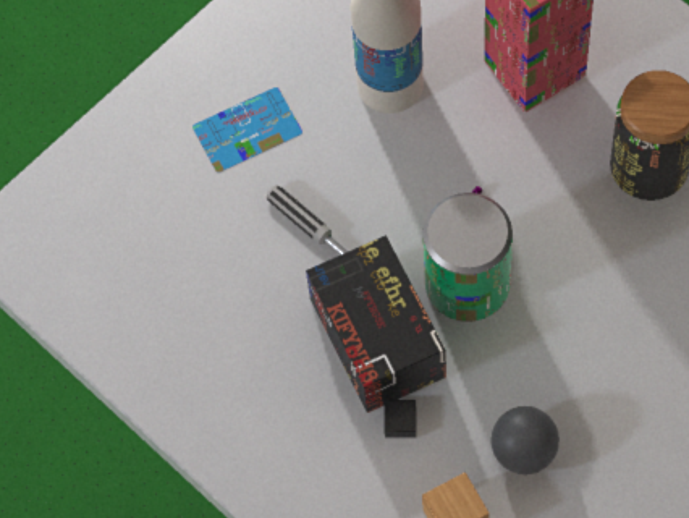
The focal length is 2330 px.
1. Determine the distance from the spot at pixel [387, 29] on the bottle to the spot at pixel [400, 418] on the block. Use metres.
0.33
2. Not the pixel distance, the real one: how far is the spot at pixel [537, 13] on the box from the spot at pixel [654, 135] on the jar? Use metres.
0.14
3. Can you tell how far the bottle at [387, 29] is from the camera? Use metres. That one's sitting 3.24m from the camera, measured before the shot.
3.24
